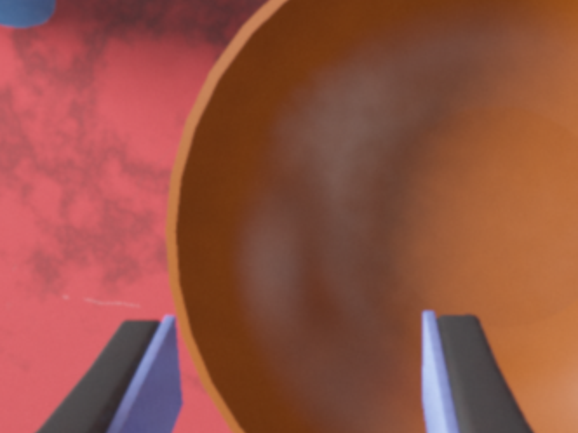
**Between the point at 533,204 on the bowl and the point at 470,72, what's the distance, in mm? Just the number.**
47

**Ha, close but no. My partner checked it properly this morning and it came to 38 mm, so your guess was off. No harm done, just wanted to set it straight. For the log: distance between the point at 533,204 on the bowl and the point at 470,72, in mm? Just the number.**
38

